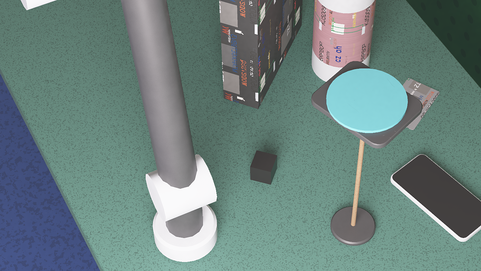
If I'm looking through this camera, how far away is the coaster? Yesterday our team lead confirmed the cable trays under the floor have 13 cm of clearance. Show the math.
Real size ≈ 9.5 cm
Edges: (326, 100), (407, 100)
Size in pixels = 407 - 326 = 81 px
Focal length ≈ 1130 px
Depth = focal length * real size / size in pixels = 1130 * 9.5 / 81 = 132.5 cm
